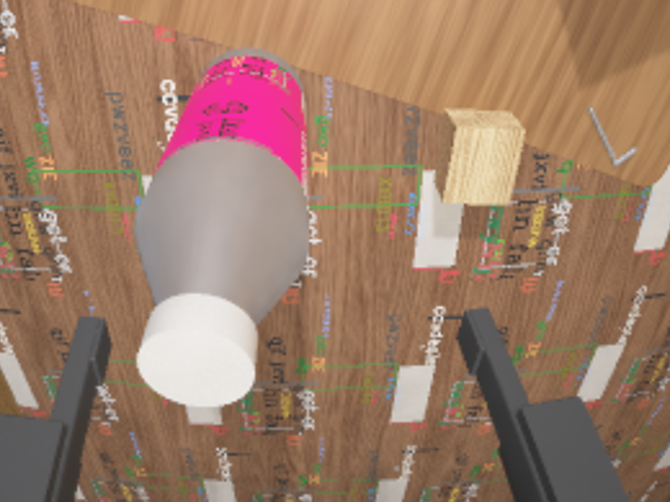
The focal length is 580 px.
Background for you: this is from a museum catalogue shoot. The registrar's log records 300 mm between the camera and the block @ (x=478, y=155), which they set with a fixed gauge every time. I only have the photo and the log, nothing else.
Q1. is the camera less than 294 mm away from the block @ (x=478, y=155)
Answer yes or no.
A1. no

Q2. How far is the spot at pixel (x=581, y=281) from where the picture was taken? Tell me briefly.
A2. 395 mm from the camera.

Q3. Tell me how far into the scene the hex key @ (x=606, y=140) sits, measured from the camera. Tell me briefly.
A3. It's 325 mm away.

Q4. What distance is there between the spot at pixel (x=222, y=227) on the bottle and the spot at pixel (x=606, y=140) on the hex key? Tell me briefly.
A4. 264 mm

